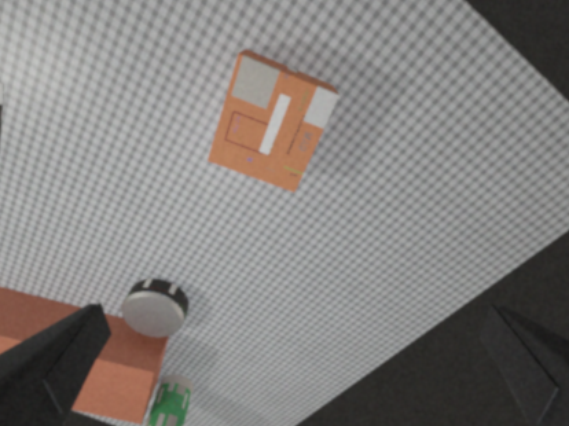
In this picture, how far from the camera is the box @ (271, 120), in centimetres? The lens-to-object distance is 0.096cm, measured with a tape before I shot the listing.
Roughly 28.4cm. The 0.096cm figure must have the wrong number or unit.
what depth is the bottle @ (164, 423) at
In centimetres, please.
approx. 48.2cm
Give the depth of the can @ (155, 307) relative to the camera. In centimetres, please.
approx. 42.3cm
